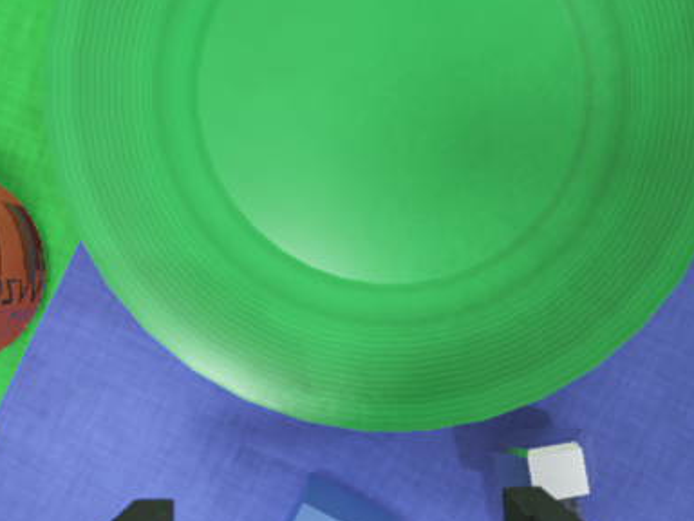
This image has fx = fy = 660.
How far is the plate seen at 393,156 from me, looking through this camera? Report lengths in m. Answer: It's about 0.246 m away.
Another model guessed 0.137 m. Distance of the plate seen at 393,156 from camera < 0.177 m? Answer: no
